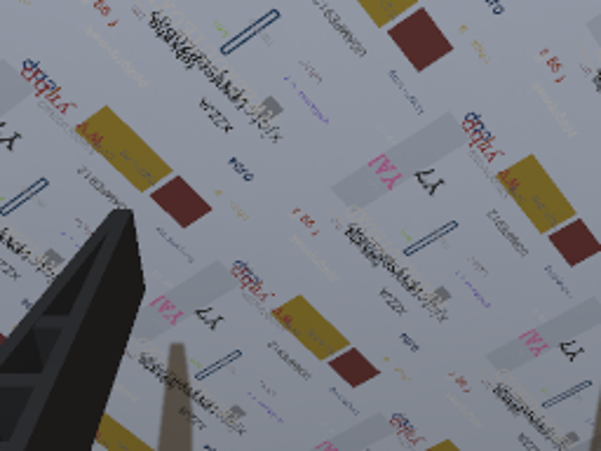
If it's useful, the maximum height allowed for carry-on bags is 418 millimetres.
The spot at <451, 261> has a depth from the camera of 157 millimetres.
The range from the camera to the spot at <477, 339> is 169 millimetres.
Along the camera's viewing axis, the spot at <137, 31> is 130 millimetres out.
